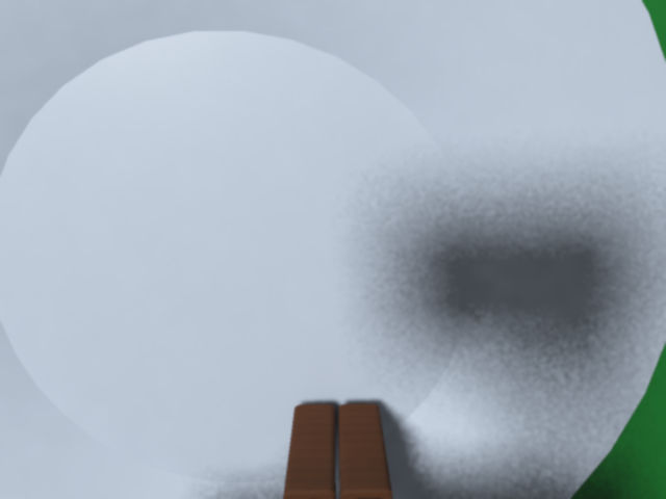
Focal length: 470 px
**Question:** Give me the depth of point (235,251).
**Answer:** I'd estimate 0.101 metres.

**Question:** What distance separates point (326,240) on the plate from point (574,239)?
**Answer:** It comes to 0.051 metres.

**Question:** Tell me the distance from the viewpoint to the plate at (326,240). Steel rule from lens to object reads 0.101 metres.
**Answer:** According to the information above, 0.101 metres.

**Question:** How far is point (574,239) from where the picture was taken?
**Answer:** The camera is 0.096 metres from point (574,239).

